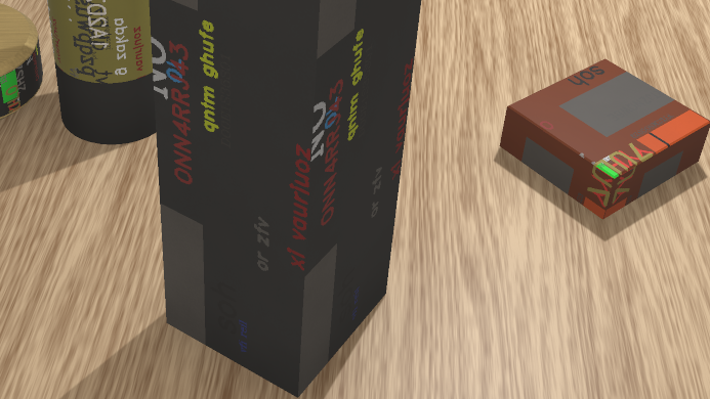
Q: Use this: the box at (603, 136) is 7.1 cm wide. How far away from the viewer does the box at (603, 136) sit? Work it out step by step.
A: Real span ≈ 7.1 cm (your figure)
Edges: (542, 89), (668, 178)
Span in pixels = √((668 - 542)² + (178 - 89)²) = 154 px
Focal length ≈ 1060 px
Depth = focal length × real span / span in pixels = 1060 × 7.1 / 154 = 48.9 cm
